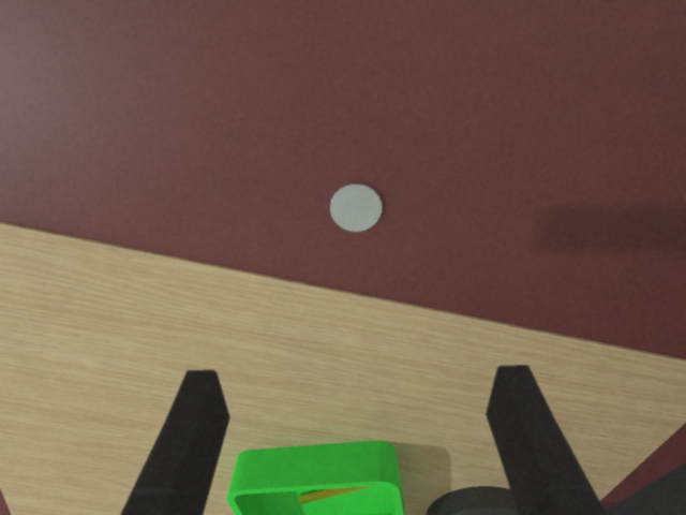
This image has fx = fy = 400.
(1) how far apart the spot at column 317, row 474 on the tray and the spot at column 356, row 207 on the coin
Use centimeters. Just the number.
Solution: 20
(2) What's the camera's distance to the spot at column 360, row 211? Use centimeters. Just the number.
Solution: 20.2
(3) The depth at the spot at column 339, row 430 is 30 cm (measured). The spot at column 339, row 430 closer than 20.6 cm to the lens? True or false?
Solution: False
